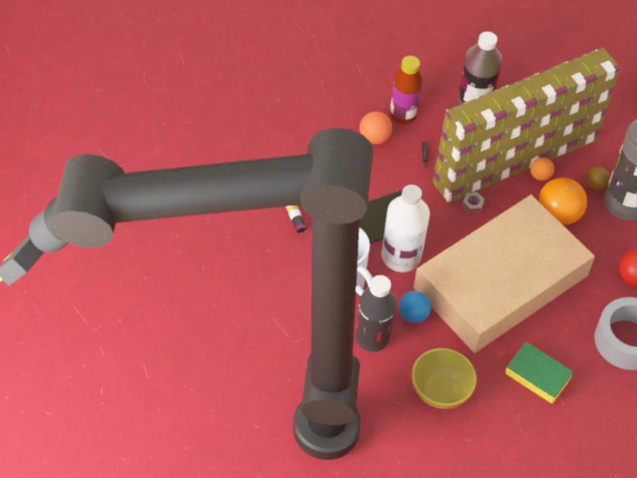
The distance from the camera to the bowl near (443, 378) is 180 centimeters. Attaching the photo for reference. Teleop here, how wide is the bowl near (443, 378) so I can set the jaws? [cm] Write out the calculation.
Depth ~ 180.0 cm (from the question)
Edges: (421, 355), (465, 400)
Apparent size = sqrt((465 - 421)**2 + (400 - 355)**2) = 63 px
Focal length ~ 1480 px
Physical size = depth * apparent size / focal length = 180.0 * 63 / 1480 = 7.7 cm
